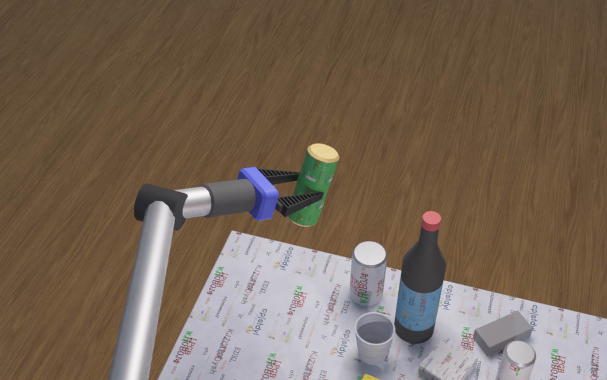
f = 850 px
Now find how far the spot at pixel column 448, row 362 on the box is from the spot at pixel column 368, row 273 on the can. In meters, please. approx. 0.21 m
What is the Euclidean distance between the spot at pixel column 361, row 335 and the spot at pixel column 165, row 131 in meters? approx. 2.06 m
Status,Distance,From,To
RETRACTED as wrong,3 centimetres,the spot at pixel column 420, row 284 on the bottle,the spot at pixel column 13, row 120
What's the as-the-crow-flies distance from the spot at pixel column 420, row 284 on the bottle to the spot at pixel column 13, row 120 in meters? approx. 2.49 m
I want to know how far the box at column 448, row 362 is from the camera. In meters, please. approx. 1.53 m
